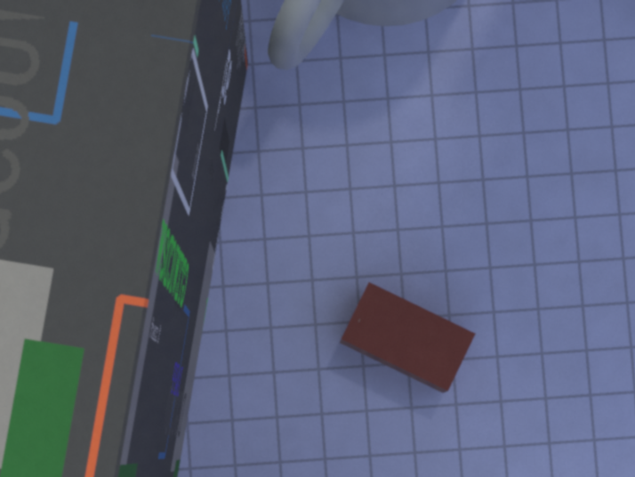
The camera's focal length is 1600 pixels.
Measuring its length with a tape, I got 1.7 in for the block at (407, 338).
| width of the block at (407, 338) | 1 in. |
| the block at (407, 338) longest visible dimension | 1.7 in. |
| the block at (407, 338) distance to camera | 23.2 in. |
